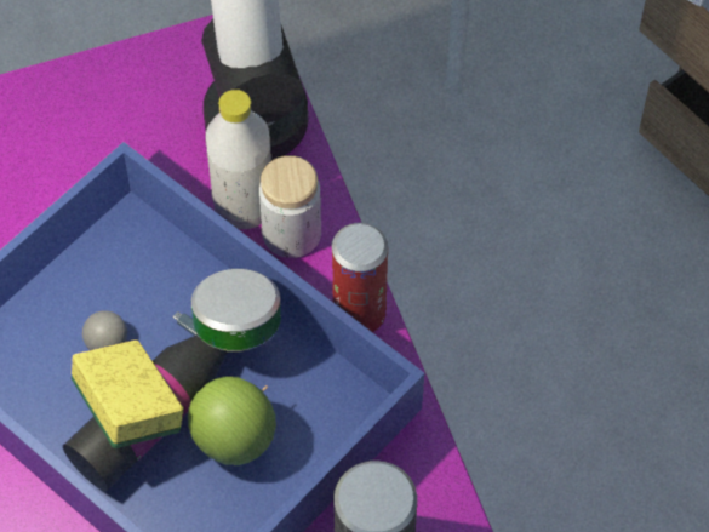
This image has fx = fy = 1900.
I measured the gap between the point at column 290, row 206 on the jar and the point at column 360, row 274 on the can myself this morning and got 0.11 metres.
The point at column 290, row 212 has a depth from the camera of 1.75 metres.
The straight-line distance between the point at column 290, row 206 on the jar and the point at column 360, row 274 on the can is 0.11 metres.
